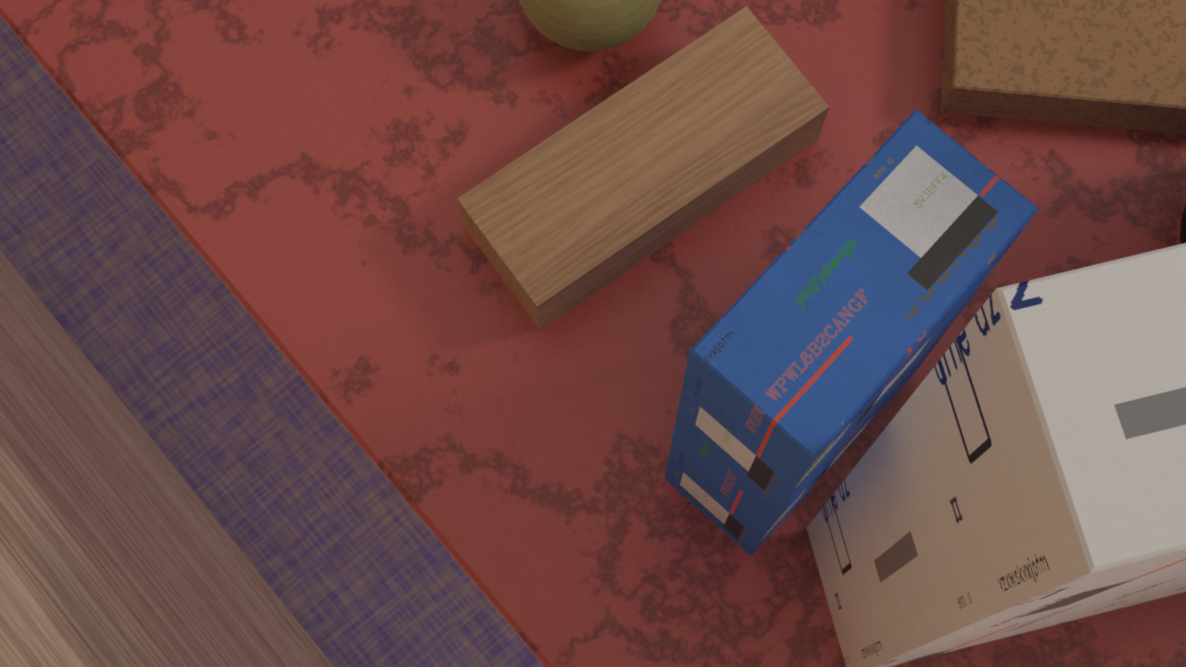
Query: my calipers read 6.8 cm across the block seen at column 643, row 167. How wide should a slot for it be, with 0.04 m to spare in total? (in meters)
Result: 0.108 m
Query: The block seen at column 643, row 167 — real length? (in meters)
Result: Roughly 0.161 m
